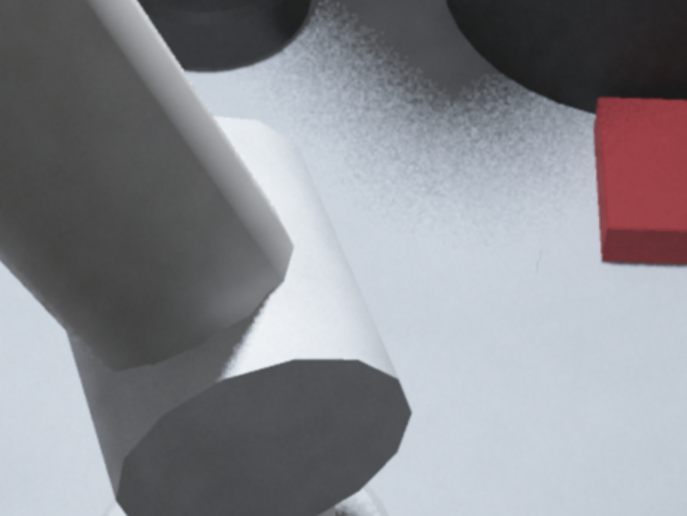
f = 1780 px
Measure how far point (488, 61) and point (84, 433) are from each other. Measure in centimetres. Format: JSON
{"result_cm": 26.6}

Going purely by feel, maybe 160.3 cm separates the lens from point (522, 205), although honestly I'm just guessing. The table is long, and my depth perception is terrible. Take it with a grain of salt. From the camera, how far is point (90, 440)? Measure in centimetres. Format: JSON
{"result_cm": 70.3}

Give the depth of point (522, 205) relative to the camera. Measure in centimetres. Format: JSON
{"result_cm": 77.8}

